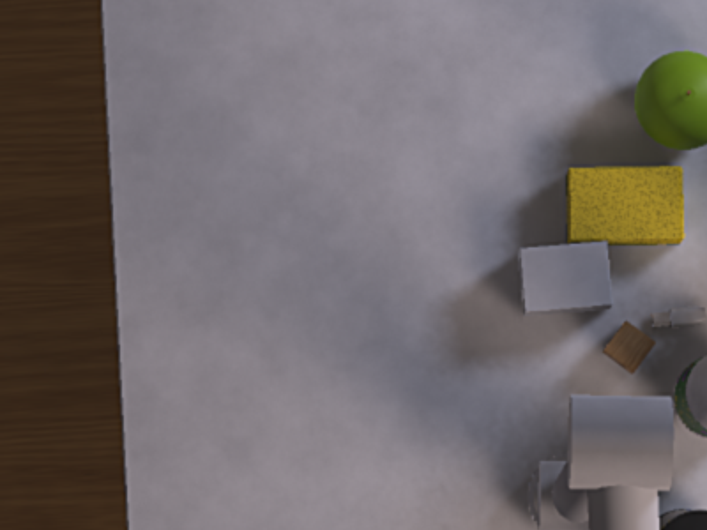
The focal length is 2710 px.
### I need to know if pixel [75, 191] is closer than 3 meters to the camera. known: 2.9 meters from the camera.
yes

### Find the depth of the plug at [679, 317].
The depth is 2.1 meters.

